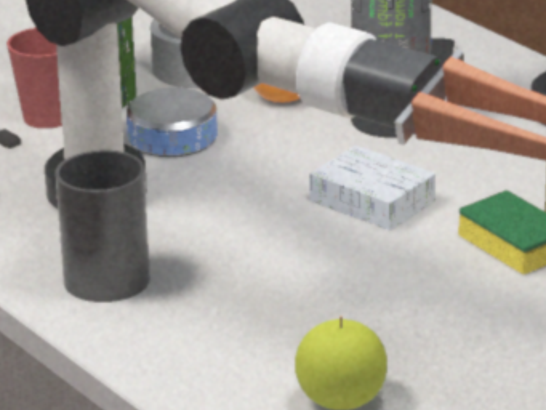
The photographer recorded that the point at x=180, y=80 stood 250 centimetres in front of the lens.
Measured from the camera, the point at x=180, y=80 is 250 centimetres away.
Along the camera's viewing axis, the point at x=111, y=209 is 206 centimetres out.
